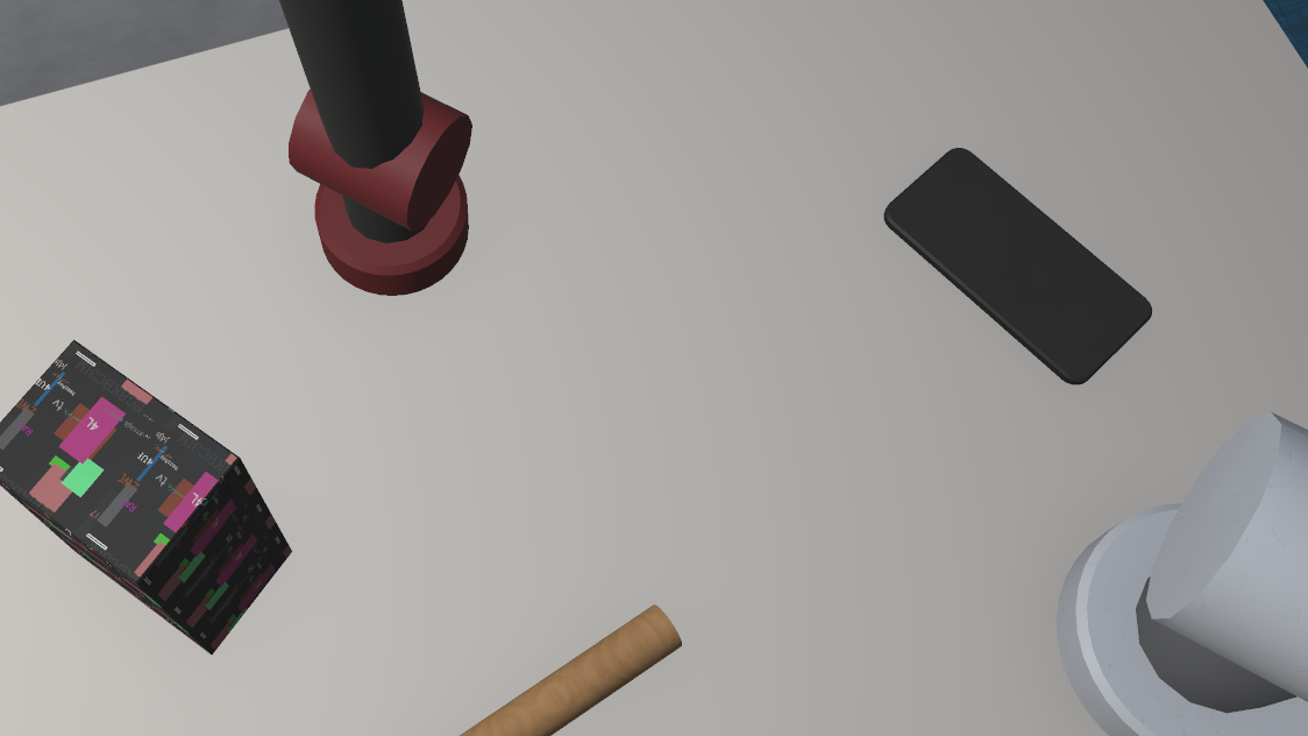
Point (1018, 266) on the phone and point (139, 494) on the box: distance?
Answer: 50.7 cm
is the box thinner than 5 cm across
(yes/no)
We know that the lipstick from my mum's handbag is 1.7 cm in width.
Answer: No
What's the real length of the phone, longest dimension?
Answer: 14.6 cm
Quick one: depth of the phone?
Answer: 80.2 cm
